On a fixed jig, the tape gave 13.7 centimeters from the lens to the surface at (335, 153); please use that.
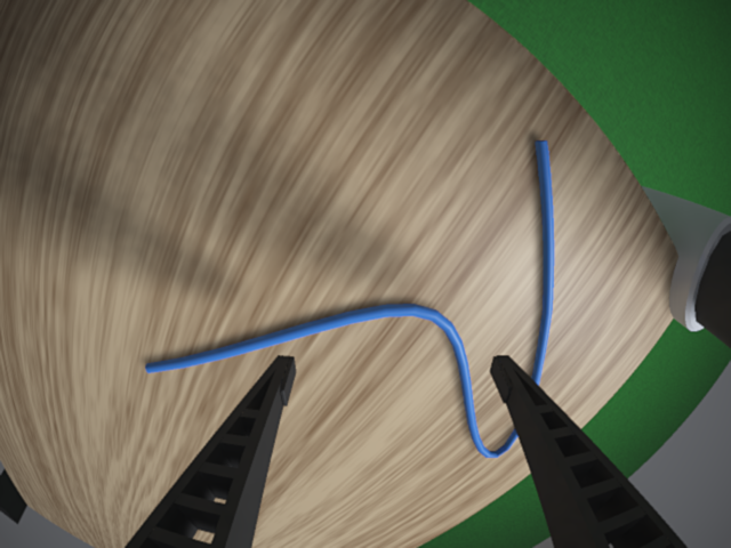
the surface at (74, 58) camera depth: 9.7 centimeters.
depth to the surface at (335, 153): 13.7 centimeters.
